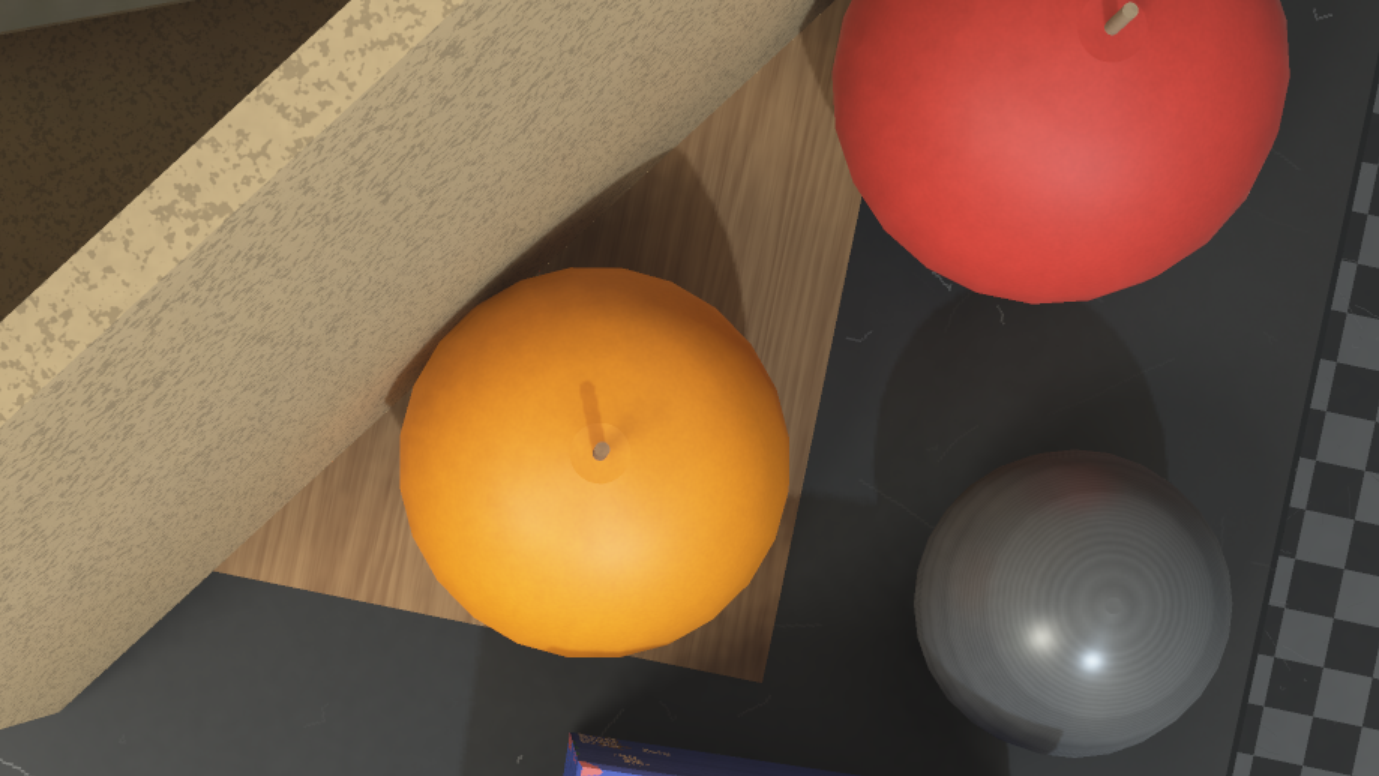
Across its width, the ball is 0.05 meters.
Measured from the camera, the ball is 0.33 meters away.
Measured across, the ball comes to 0.05 meters.
